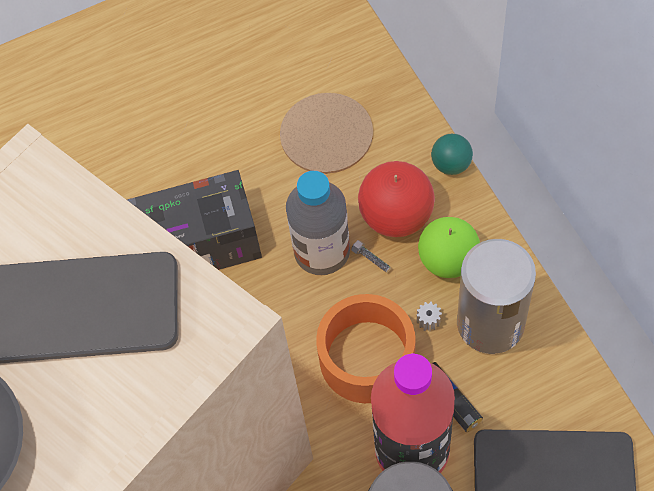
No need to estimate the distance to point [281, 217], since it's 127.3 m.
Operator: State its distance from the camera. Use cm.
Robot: I think there's been a mix-up: it looks like 127.3 cm, not 127.3 m.
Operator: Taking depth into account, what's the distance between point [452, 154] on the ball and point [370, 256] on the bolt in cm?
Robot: 13.3 cm
